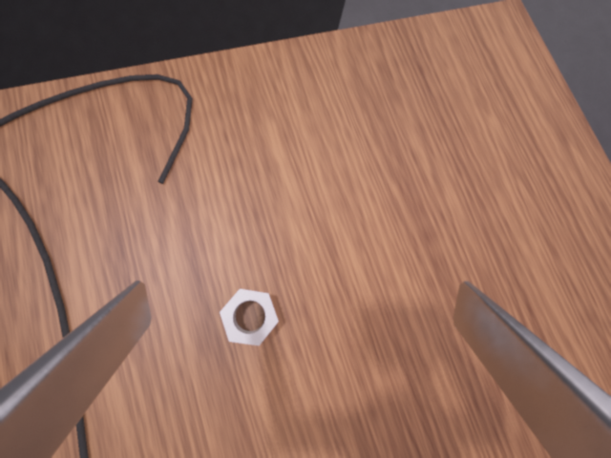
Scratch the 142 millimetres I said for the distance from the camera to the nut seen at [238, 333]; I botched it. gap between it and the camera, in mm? About 188 millimetres.
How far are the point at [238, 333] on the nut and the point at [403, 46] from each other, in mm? About 279 millimetres, straight-line.
